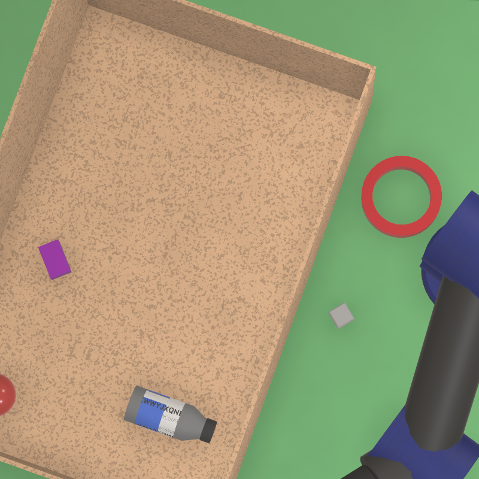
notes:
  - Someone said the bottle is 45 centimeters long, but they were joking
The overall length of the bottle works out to 11 centimeters.
